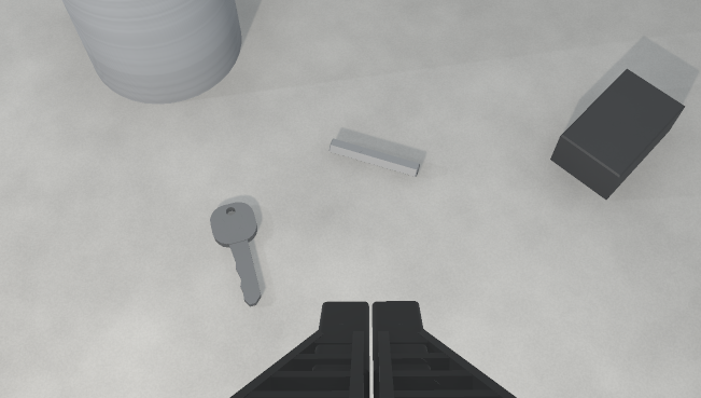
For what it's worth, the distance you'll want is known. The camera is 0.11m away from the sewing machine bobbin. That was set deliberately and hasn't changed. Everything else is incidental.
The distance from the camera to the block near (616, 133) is 0.32m.
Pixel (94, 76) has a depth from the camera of 0.36m.
